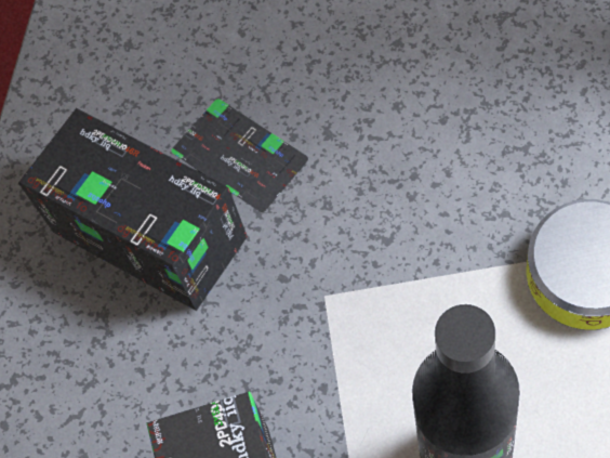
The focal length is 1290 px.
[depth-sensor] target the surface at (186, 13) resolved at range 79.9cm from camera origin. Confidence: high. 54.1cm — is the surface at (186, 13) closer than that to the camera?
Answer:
No.
